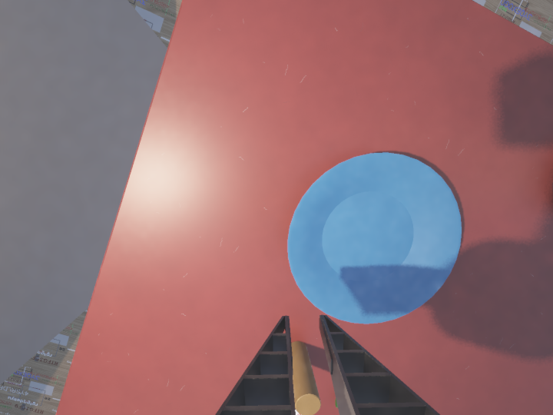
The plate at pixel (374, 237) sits 0.263 m from the camera.
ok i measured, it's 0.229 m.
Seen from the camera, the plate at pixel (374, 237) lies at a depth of 0.229 m.
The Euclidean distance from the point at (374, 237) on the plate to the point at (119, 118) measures 0.65 m.
